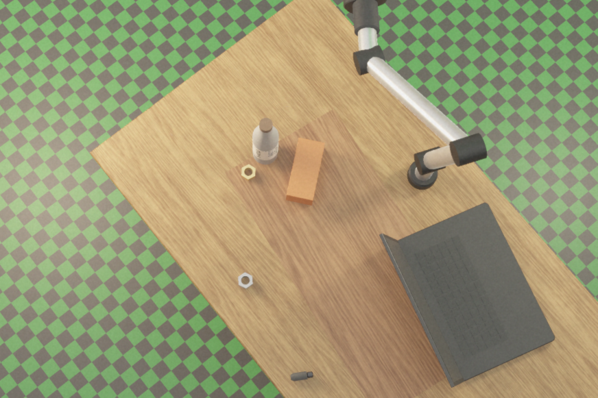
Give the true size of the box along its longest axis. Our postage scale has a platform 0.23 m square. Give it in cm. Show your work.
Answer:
Distance ~ 264.4 cm
Endpoints: (298, 202), (311, 140)
Apparent span = sqrt((311 - 298)**2 + (202 - 140)**2) = 63 px
Focal length ~ 1130 px
Physical span = distance * apparent span / focal length = 264.4 * 63 / 1130 = 14.7 cm
